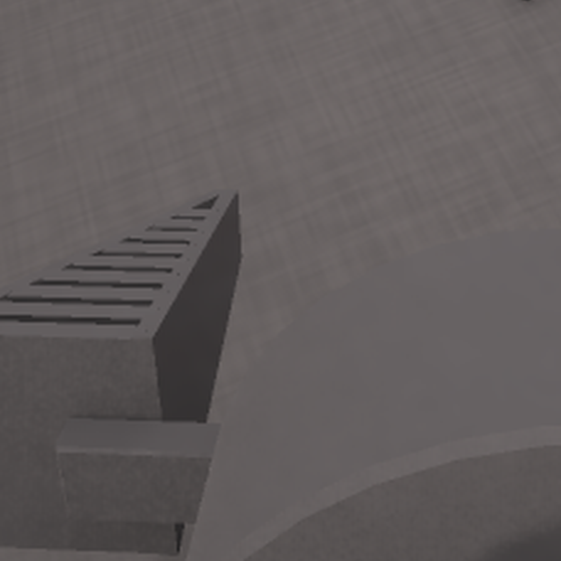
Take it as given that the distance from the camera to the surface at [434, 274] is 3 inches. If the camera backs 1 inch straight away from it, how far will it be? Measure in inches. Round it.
4 inches.
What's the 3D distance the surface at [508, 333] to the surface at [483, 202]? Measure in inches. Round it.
7 inches.
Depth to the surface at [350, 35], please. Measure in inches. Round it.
10 inches.
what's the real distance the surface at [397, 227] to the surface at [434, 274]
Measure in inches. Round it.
6 inches.
